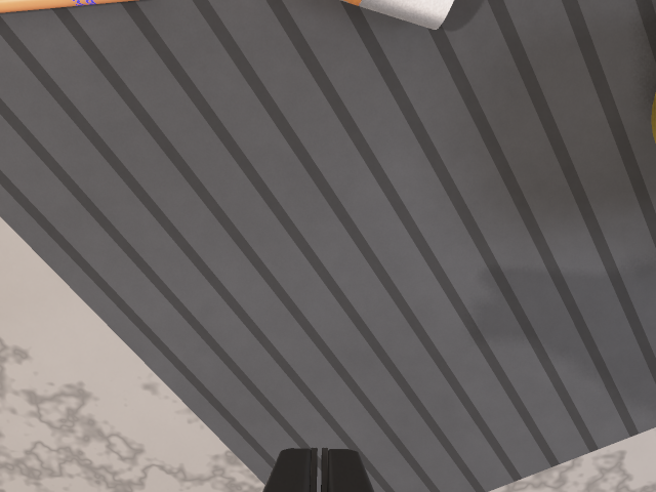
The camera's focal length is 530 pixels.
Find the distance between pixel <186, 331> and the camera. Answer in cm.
28.8 cm

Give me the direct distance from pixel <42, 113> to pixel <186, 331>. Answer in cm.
12.9 cm

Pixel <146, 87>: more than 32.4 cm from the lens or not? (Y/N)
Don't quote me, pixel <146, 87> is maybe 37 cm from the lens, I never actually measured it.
N

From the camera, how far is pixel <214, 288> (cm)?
27.5 cm

